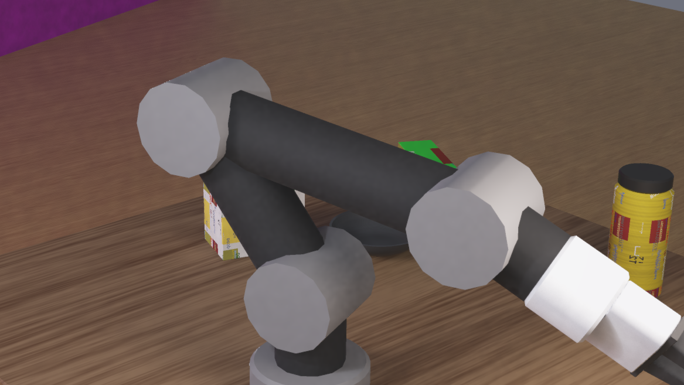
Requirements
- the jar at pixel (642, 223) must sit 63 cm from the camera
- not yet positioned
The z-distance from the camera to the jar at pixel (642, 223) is 128 cm.
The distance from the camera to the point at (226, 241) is 139 cm.
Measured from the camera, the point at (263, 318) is 107 cm away.
